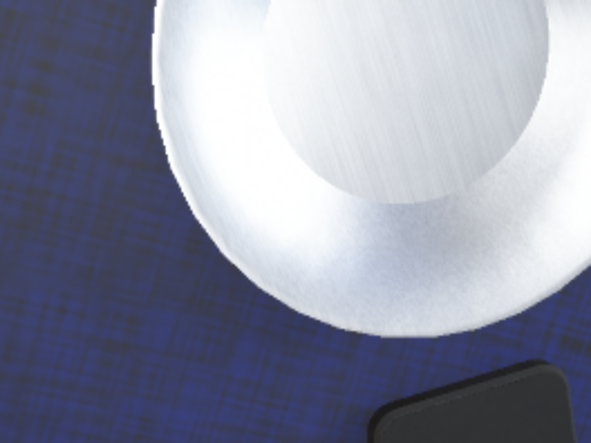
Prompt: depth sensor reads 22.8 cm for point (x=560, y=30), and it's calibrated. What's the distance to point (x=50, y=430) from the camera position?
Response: around 21.3 cm

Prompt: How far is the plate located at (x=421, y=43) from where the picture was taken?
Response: around 21.9 cm

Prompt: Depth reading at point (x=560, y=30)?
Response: 22.8 cm

